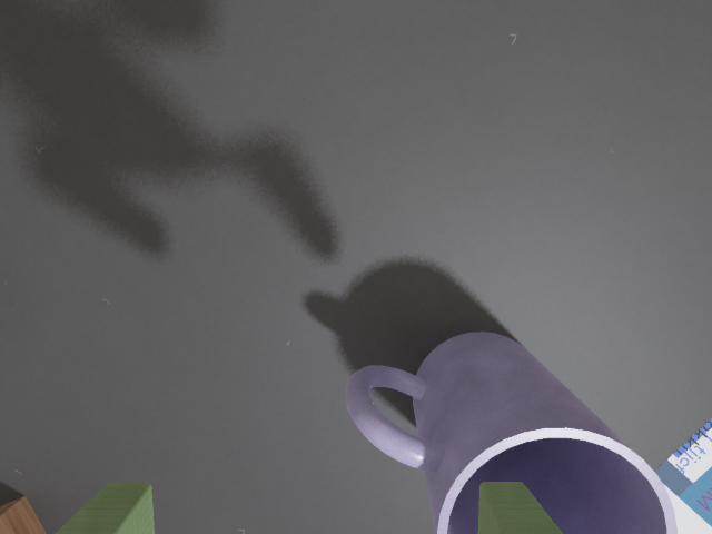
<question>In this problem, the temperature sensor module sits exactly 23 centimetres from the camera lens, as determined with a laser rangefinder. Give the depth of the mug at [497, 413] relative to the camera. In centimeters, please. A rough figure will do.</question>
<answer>Estimated at 16 centimetres.</answer>
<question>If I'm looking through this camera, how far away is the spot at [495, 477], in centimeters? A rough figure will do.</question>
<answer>About 23 centimetres from the camera.</answer>
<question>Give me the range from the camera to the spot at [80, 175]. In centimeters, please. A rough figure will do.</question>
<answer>Close to 25 centimetres.</answer>
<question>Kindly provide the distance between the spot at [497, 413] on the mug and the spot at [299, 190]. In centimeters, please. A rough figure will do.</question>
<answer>Roughly 15 centimetres.</answer>
